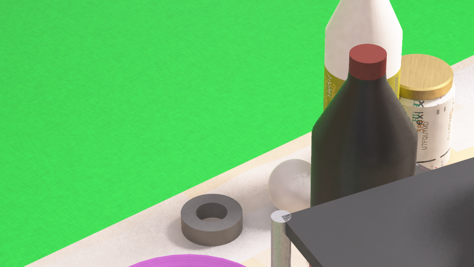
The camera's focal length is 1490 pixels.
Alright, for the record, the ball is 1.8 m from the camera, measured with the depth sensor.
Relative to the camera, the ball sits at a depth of 1.8 m.
